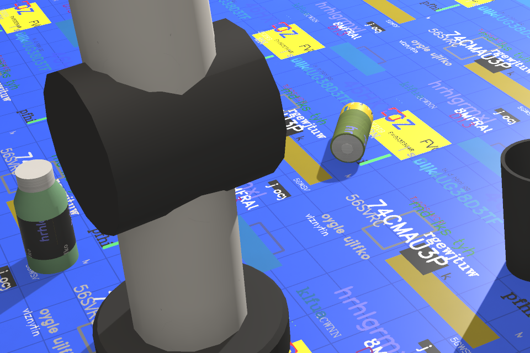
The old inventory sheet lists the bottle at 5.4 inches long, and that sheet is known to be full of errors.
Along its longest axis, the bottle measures 3.8 inches.
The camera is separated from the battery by 38 inches.
